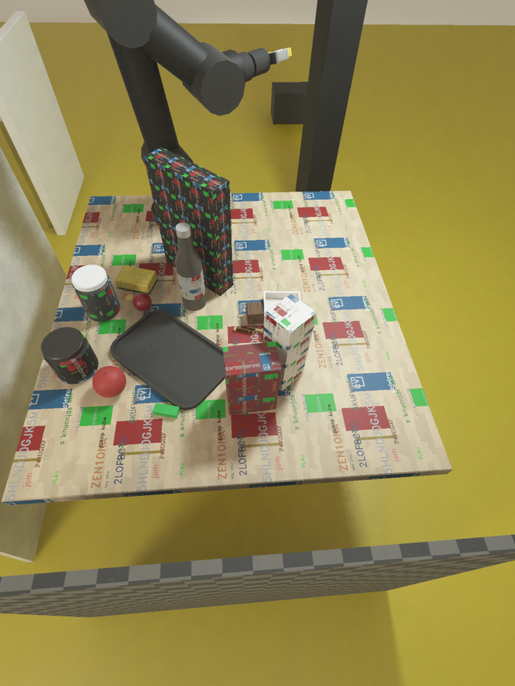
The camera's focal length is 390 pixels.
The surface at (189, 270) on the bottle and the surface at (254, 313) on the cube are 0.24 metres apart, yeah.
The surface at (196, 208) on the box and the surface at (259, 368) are 0.51 metres apart.
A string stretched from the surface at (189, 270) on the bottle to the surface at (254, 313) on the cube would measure 0.24 metres.
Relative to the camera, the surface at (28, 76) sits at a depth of 2.31 metres.
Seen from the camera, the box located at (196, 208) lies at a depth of 1.1 metres.
